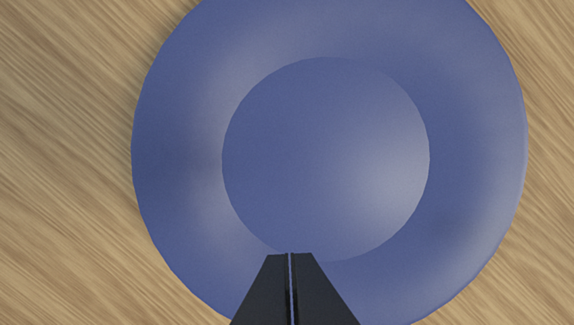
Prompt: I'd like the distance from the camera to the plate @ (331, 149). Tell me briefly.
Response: Close to 17.8 cm.

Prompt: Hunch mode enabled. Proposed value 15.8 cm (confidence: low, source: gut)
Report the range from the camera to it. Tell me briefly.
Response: 17.8 cm, roughly.

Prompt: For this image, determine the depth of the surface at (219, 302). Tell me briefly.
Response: I'd say 18 cm.

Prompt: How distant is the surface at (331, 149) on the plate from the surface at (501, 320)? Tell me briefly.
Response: Roughly 17 cm.

